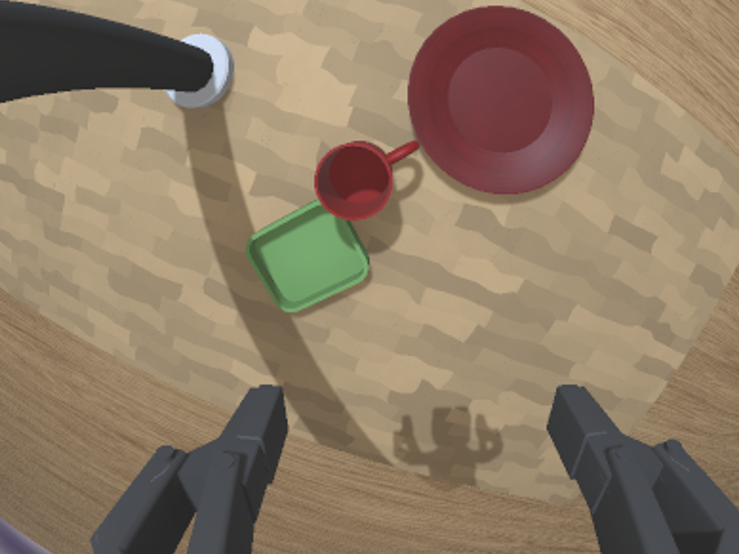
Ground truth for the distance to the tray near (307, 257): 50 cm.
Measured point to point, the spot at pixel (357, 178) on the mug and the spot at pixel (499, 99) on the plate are 18.7 cm apart.
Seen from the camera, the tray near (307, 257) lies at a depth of 50 cm.
